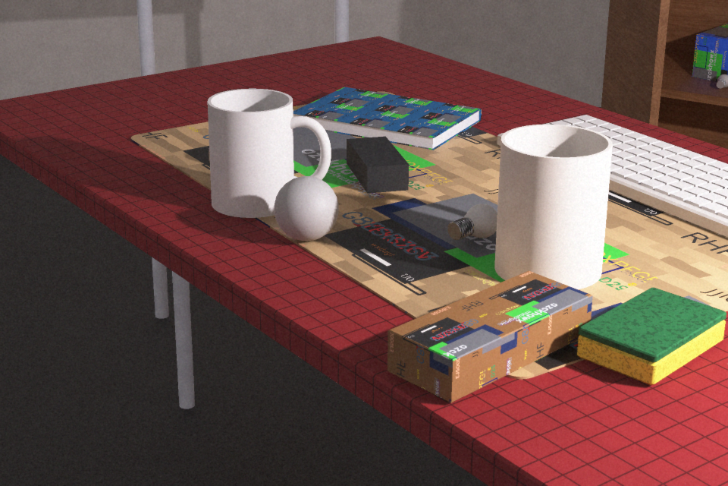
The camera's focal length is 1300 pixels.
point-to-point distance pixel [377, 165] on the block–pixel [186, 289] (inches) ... 41.3
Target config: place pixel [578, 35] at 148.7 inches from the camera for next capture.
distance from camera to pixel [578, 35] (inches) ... 156.6
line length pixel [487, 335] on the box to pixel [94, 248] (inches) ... 87.2
